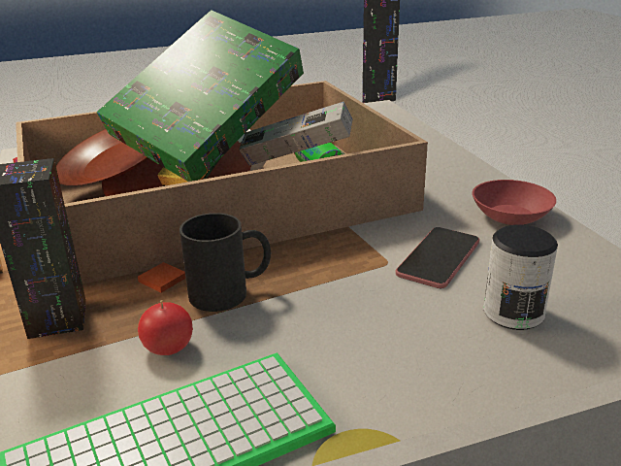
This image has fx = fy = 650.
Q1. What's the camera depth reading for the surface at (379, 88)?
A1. 146.9 inches

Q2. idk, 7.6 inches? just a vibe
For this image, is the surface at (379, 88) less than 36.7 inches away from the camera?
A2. No

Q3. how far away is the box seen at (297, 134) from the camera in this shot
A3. 40.1 inches

